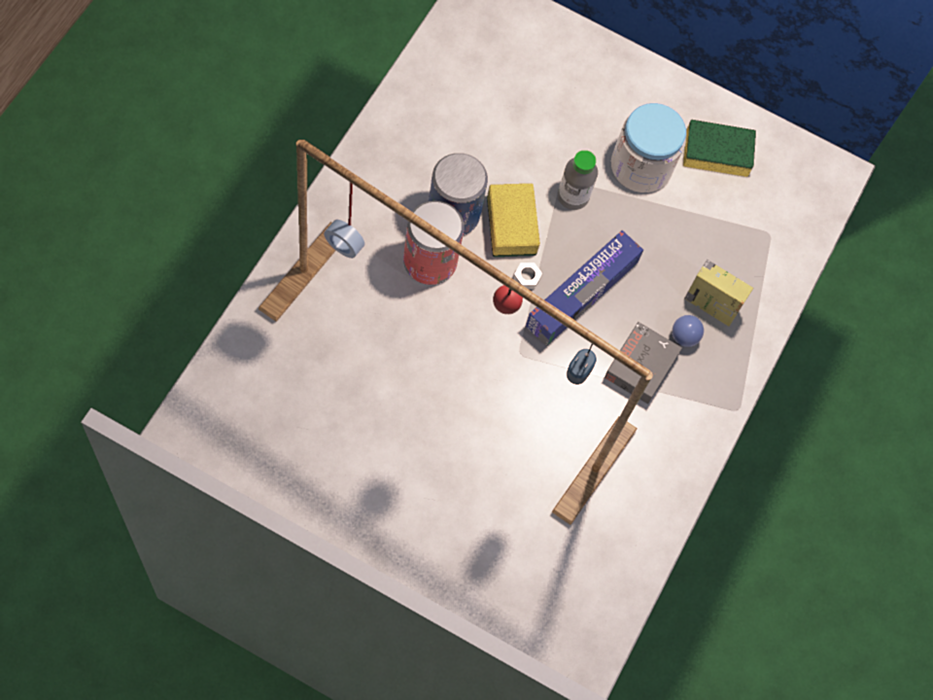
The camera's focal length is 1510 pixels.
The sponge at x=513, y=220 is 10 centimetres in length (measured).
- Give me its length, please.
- 10 centimetres
